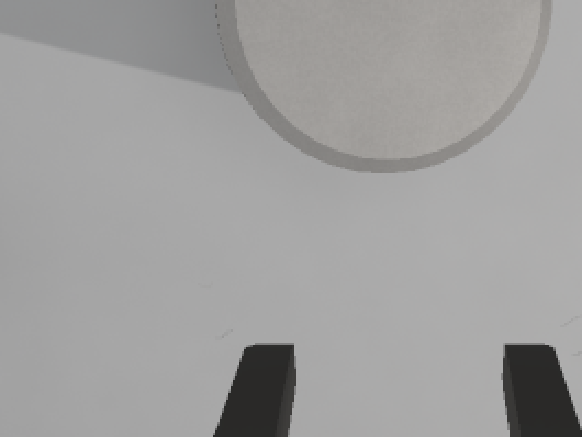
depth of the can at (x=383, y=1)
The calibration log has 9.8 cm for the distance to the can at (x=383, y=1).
9.8 cm

